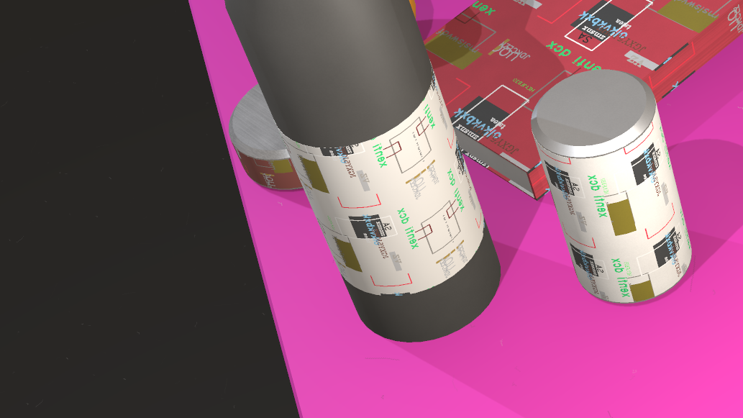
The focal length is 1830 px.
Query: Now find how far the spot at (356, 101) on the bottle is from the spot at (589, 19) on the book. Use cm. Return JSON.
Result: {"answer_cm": 29.1}
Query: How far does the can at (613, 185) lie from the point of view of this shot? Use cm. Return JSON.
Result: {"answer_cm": 94.4}
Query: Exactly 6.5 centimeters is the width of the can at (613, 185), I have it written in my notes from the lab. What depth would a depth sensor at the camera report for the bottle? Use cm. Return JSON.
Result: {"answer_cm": 92.1}
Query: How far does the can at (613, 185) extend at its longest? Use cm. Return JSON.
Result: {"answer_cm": 13.4}
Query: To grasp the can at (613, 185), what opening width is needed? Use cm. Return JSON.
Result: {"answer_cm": 6.5}
